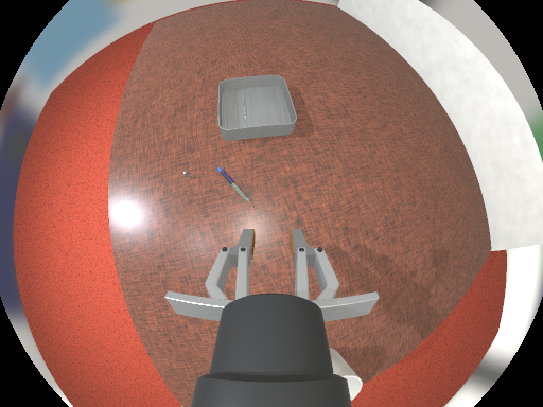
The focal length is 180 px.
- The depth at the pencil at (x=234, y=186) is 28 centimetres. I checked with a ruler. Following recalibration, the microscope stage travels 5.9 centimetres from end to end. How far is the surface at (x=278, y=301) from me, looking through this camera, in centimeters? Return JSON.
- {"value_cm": 7.3}
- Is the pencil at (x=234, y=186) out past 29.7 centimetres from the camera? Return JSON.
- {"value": false}
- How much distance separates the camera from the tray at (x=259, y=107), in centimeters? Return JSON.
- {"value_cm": 32.3}
